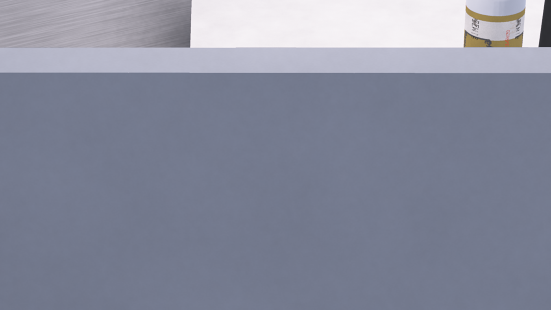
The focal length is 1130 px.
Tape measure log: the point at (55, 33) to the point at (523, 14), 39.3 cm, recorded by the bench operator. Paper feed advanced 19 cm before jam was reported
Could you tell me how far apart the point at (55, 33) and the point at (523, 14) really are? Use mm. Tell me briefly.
From what you told me, 393 millimeters.

